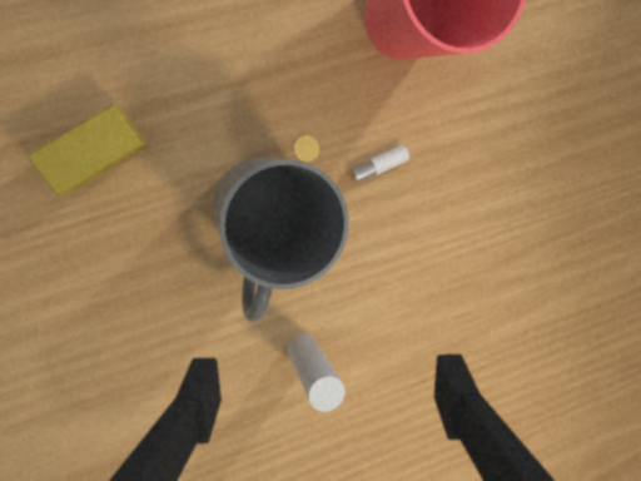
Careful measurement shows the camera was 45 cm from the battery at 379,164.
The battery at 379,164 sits 45 cm from the camera.
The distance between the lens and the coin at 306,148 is 44.4 cm.
